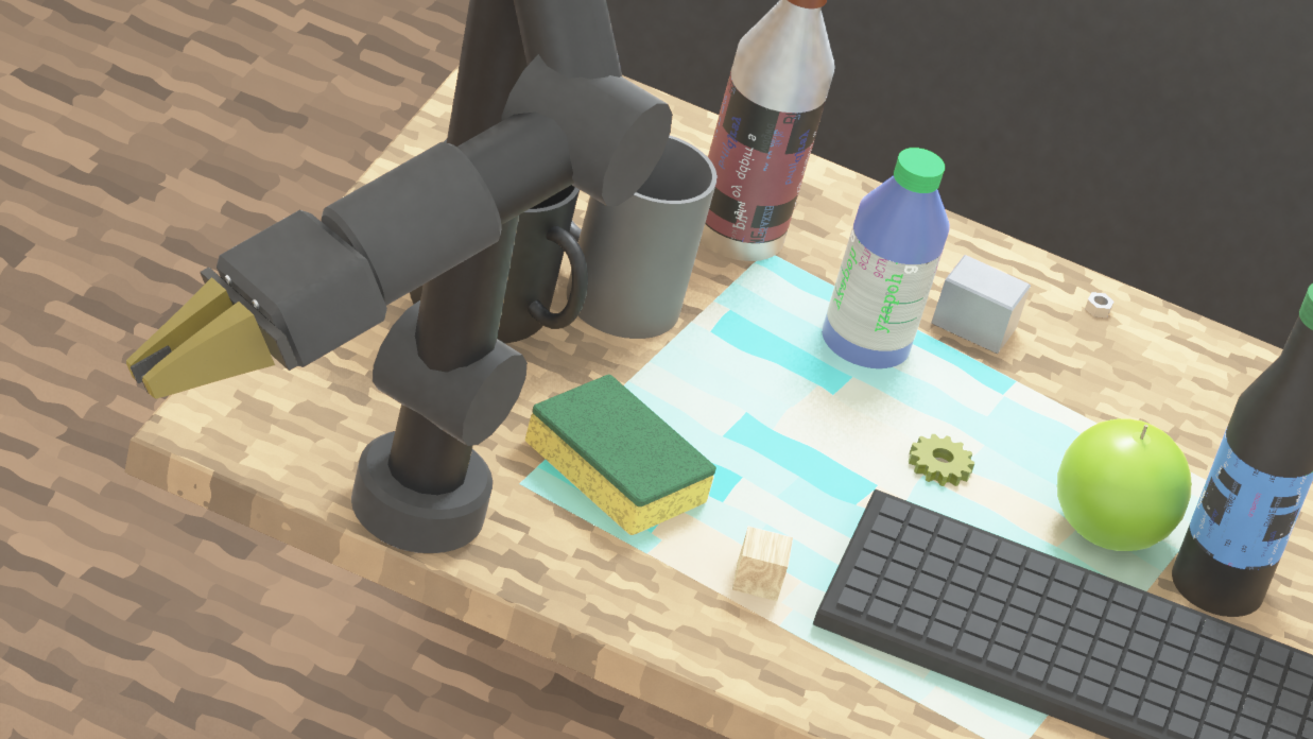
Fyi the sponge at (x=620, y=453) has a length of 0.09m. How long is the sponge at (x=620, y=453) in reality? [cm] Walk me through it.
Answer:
True size = 9.0 cm, as given
So the length is 9.0 cm.
